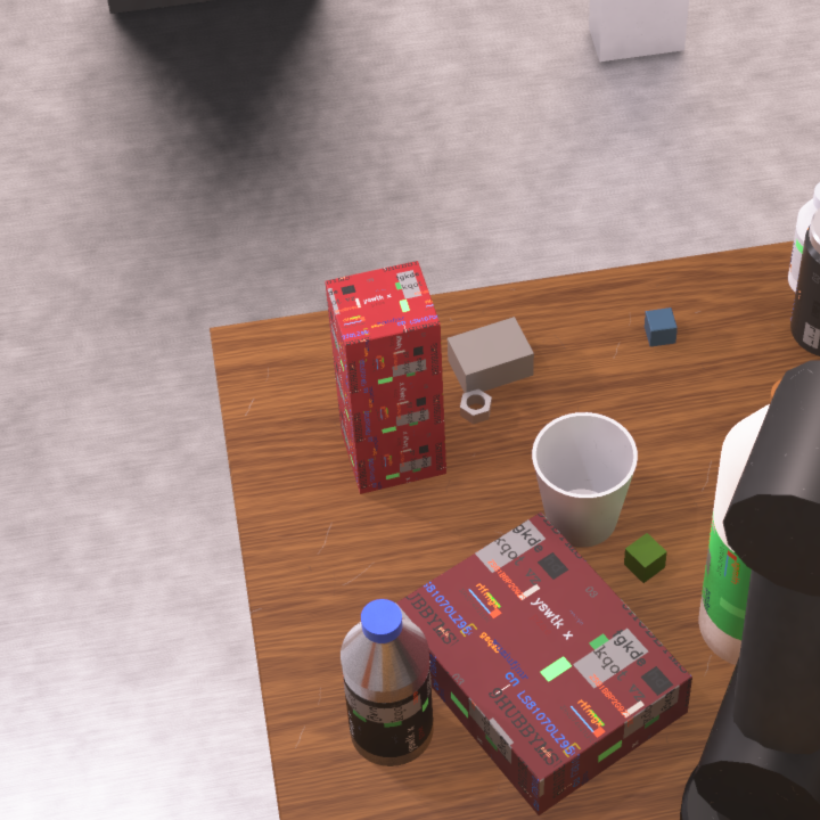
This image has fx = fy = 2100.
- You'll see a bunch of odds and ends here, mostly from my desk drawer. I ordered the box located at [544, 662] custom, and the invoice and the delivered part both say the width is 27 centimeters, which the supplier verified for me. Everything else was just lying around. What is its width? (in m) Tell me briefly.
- 0.27 m wide.
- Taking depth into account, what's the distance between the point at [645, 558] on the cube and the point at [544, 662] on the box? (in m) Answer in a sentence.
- It comes to 0.2 m.
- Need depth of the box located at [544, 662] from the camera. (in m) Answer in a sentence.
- It's 2.18 m away.
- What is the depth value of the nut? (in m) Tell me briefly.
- 2.47 m from the camera.
